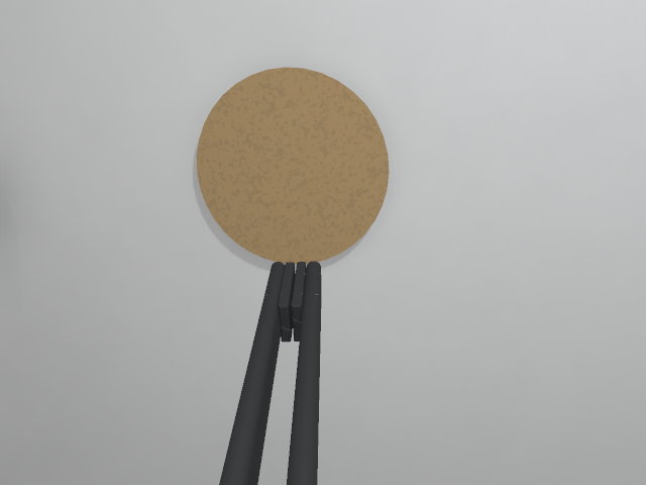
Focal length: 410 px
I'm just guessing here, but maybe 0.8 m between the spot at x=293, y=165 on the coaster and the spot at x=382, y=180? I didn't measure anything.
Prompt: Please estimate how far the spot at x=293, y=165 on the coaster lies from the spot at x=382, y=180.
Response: 0.047 m

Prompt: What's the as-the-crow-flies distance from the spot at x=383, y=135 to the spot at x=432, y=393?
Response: 0.159 m

